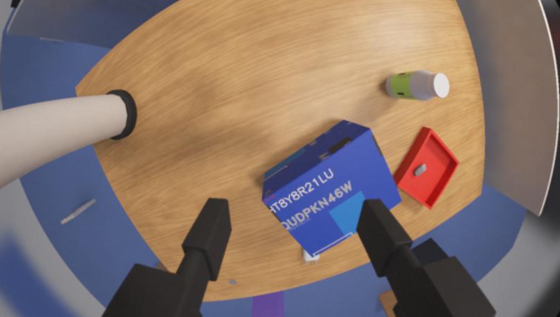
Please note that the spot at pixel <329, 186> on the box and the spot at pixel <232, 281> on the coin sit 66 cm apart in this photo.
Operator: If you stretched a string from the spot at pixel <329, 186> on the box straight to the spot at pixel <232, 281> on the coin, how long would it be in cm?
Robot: 66 cm
